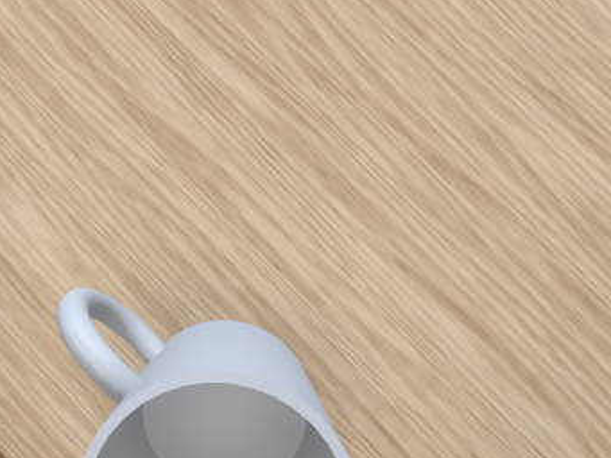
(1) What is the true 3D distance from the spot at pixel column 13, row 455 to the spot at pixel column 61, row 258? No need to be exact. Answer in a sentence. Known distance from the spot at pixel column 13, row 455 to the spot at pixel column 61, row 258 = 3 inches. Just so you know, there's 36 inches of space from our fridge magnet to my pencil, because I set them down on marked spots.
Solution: As the crow flies, the spot at pixel column 13, row 455 to the spot at pixel column 61, row 258 is 3 inches.
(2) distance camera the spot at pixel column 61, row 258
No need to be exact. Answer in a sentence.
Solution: The distance between the lens and the spot at pixel column 61, row 258 is 8 inches.
